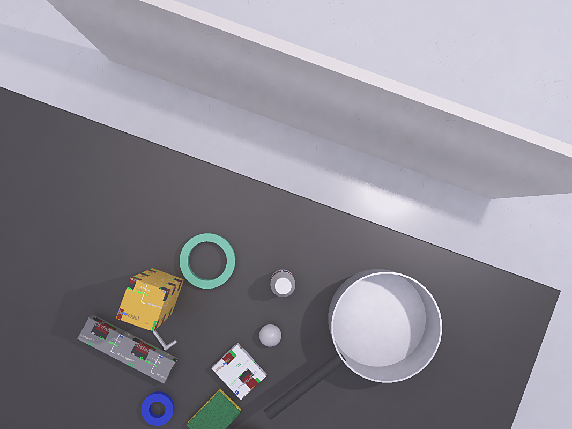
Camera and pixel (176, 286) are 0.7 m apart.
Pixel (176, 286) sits 0.7 m from the camera.
